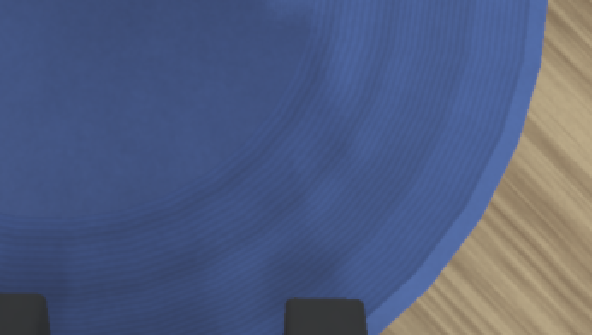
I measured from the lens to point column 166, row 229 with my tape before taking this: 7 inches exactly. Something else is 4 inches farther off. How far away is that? 11 inches
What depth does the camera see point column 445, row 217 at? 6.9 inches
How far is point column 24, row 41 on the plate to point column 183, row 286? 2 inches
